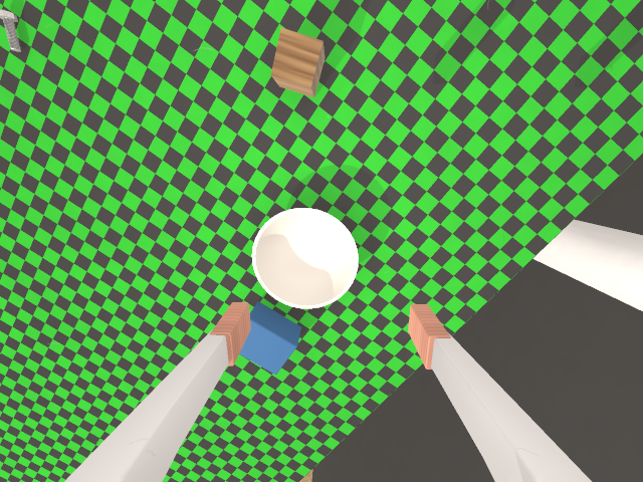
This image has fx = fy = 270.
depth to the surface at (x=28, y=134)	233 millimeters
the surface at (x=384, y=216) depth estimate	234 millimeters
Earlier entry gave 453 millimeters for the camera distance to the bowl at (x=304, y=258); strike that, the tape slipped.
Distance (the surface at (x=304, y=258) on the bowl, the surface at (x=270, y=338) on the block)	76 millimeters
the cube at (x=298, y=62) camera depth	181 millimeters
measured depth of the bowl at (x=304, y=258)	244 millimeters
